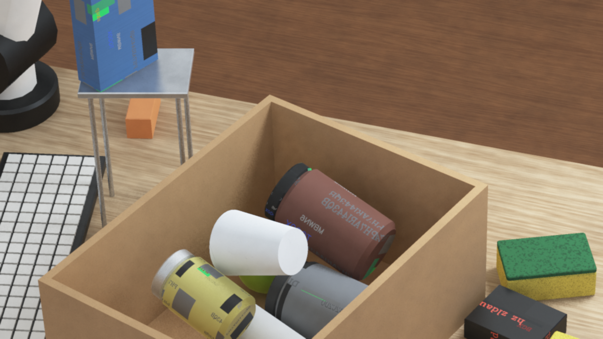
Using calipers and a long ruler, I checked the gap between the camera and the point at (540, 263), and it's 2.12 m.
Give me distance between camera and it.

2.12 m

